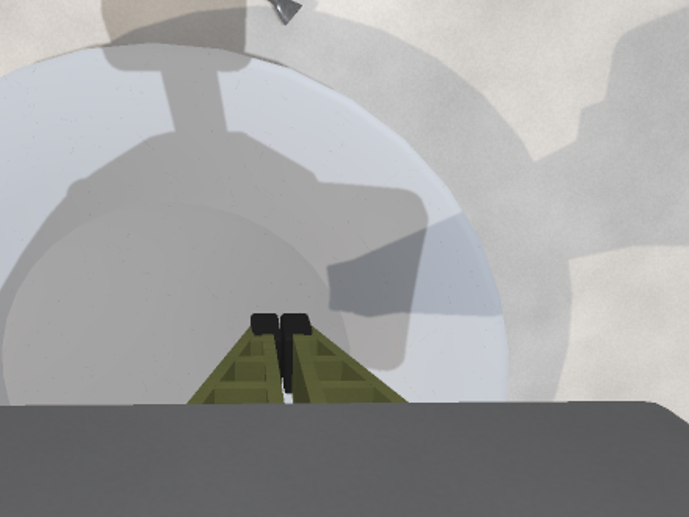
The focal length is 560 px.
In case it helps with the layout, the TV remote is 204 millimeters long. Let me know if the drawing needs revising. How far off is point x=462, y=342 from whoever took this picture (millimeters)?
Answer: 186
